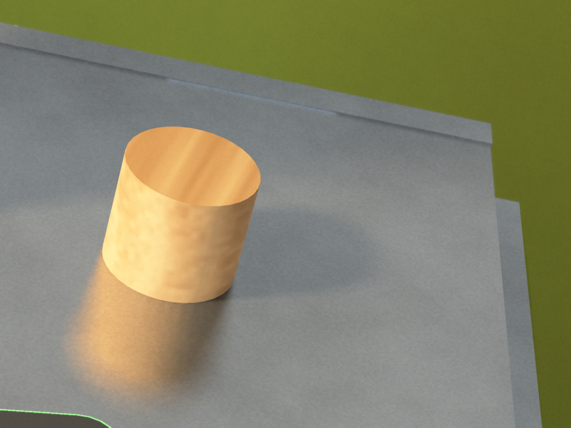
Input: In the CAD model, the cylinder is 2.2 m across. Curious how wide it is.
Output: That 2.2 m doesn't fit this picture. I'd estimate 0.03 m.
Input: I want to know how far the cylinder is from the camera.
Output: about 0.62 m
